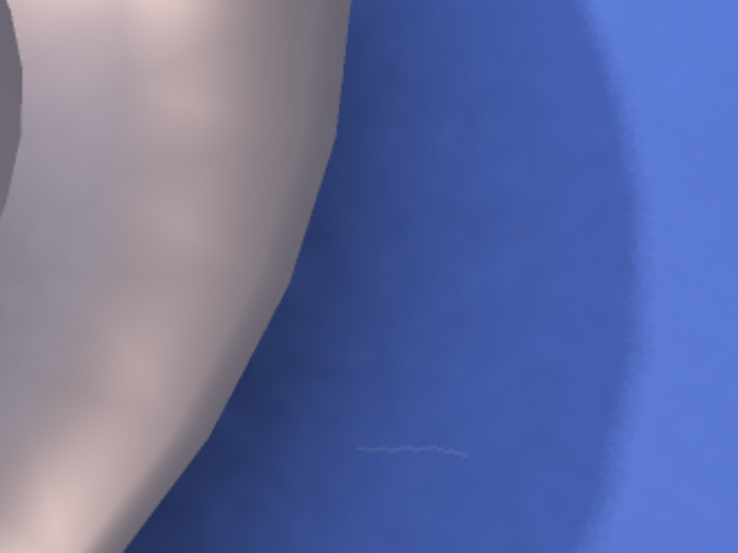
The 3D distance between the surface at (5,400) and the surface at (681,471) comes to 59mm.
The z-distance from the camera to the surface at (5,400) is 146mm.
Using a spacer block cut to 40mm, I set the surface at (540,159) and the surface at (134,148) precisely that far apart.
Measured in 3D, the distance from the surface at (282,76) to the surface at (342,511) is 40mm.
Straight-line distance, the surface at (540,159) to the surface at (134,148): 40mm.
